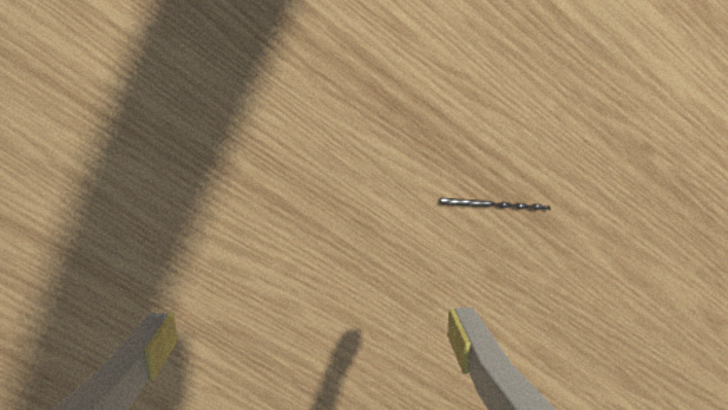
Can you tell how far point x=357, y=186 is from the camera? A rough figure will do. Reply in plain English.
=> Relative to the camera, point x=357, y=186 sits at a depth of 0.23 m.
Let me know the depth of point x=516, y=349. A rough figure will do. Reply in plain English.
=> Measured from the camera, point x=516, y=349 is 0.26 m away.
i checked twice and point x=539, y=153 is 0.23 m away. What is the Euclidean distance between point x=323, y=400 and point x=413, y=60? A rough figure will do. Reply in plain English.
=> From point x=323, y=400 to point x=413, y=60 it is 0.2 m.
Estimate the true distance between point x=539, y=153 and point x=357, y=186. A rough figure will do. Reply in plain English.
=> Going straight from point x=539, y=153 to point x=357, y=186 covers 0.1 m.
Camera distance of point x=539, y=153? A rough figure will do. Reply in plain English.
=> Along the camera's viewing axis, point x=539, y=153 is 0.23 m out.
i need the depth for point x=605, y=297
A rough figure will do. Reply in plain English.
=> The depth of point x=605, y=297 is 0.26 m.
